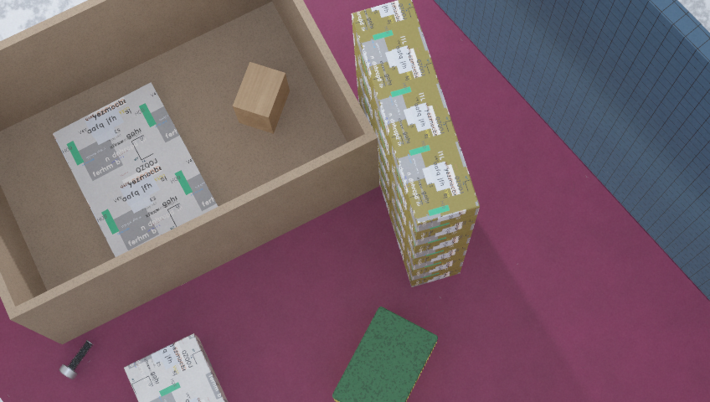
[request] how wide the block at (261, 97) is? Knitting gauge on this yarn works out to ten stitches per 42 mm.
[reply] About 54 mm.
